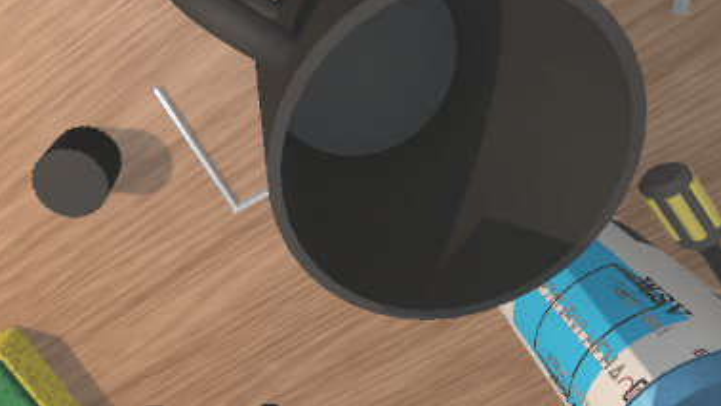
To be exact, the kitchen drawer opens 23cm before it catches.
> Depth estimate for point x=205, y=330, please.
27.1cm
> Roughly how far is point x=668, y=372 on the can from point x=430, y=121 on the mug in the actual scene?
12.8cm
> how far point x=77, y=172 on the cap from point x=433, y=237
13.2cm
